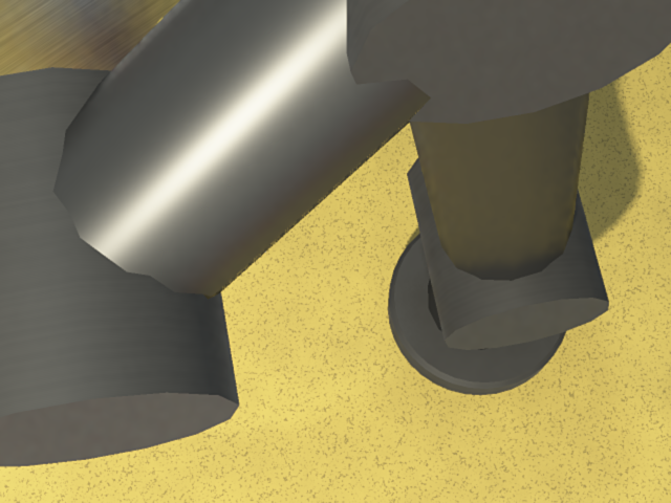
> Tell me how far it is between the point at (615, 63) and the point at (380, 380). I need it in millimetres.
546 millimetres
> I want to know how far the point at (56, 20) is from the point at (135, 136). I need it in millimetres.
377 millimetres
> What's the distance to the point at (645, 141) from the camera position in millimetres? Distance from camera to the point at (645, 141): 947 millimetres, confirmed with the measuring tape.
947 millimetres
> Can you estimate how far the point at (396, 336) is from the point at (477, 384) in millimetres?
74 millimetres
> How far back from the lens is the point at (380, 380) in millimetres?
883 millimetres
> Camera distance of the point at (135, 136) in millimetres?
357 millimetres
